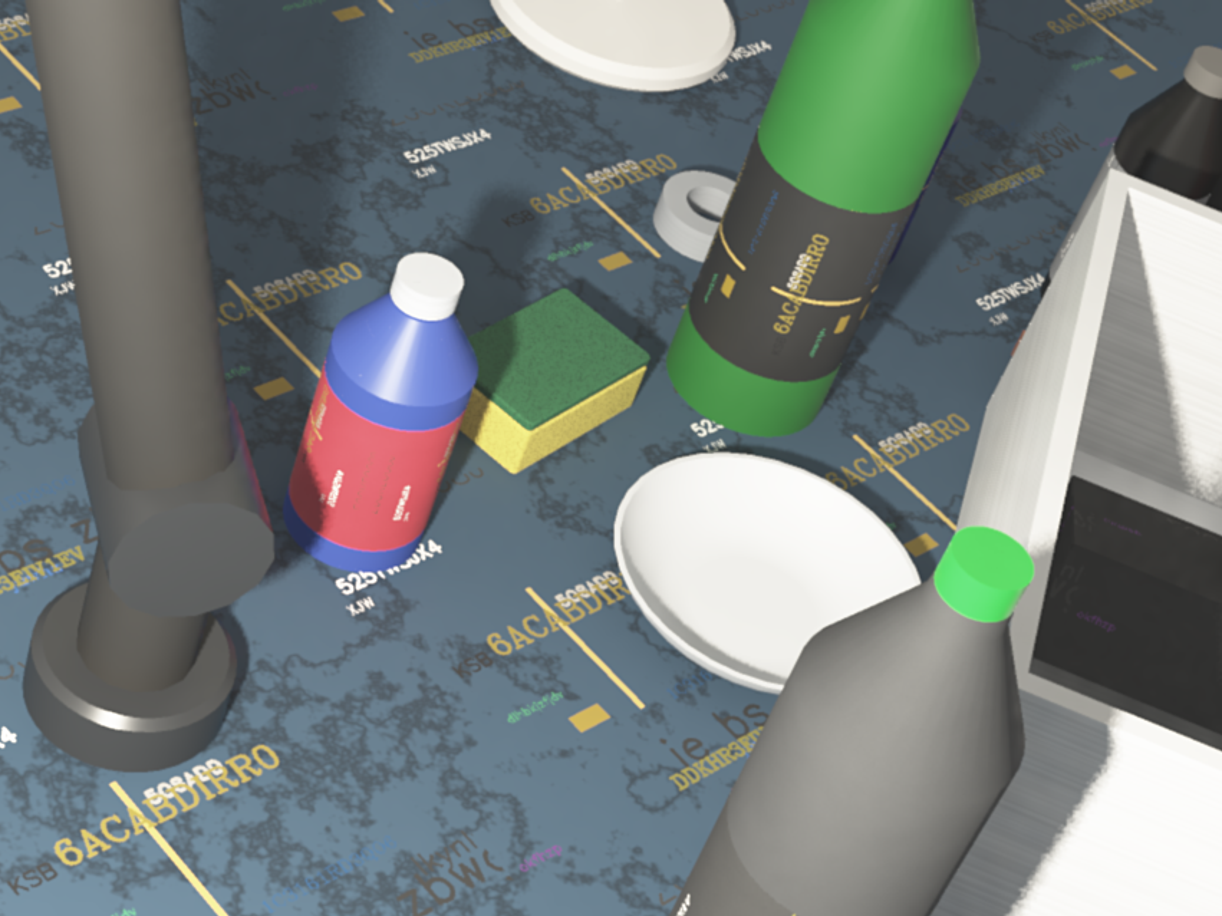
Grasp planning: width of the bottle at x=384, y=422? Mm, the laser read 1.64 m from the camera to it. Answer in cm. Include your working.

Depth = 164.0 cm (given)
Edges: (317, 388), (456, 435)
Span in the image = √((456 − 317)² + (435 − 388)²) = 147 px
Focal length ≈ 2680 px
Actual span = depth × span in the image ÷ focal length = 164.0 × 147 ÷ 2680 = 9.0 cm
